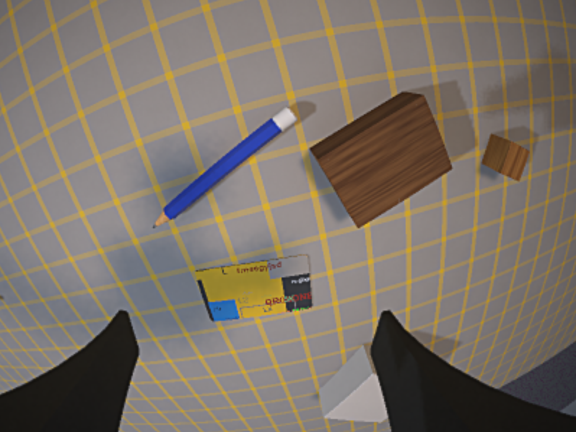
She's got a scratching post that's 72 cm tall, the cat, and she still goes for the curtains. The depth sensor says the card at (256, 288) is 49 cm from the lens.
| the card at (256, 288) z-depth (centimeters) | 49 |
